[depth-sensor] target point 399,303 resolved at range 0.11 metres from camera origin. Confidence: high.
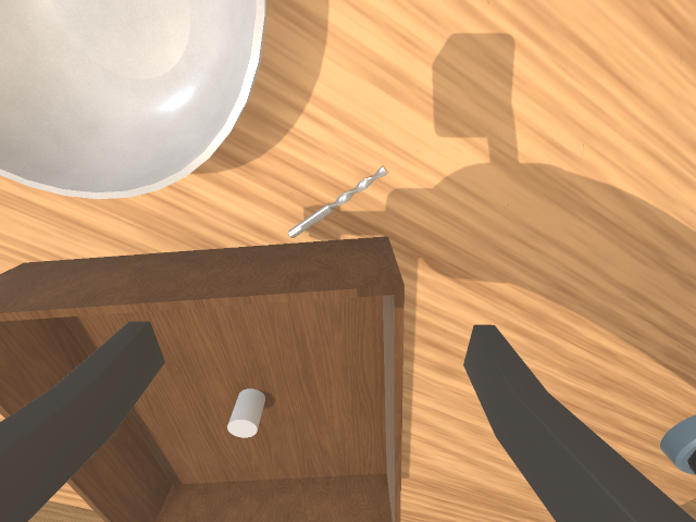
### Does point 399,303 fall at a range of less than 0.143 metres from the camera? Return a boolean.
True

